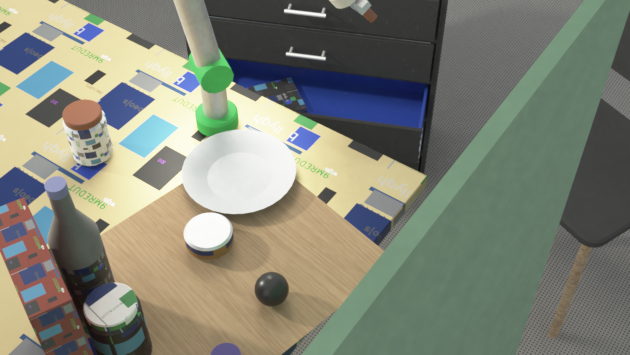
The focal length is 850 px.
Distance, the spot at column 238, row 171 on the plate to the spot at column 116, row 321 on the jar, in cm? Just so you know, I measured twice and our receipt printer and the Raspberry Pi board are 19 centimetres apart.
46 centimetres
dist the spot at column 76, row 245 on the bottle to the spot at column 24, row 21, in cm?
87 centimetres
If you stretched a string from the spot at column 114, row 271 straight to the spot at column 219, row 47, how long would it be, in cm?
121 centimetres
